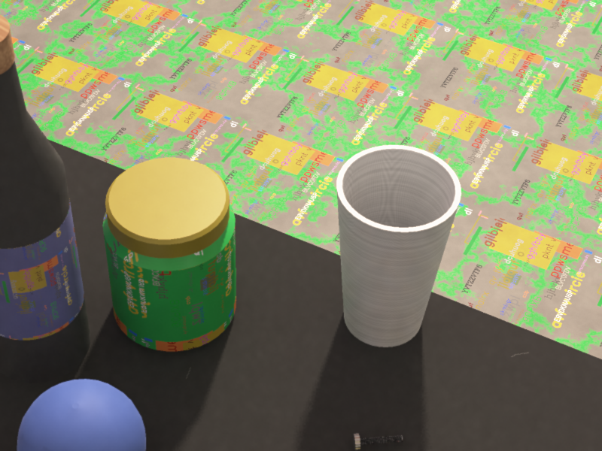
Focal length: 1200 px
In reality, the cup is 6 cm wide.
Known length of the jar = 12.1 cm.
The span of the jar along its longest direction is 12.1 cm.
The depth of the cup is 69.6 cm.
